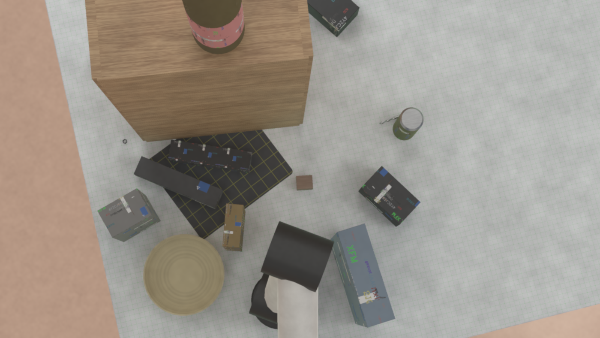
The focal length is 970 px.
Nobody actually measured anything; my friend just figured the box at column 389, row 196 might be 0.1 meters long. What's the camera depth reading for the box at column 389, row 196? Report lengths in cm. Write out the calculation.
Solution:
Physical span ≈ 11.8 cm
Endpoints: (370, 178), (408, 214)
Span in the image = √((408 - 370)² + (214 - 178)²) = 52 px
Depth = focal length · physical span / span in the image = 970 · 11.8 / 52 = 220.1 cm
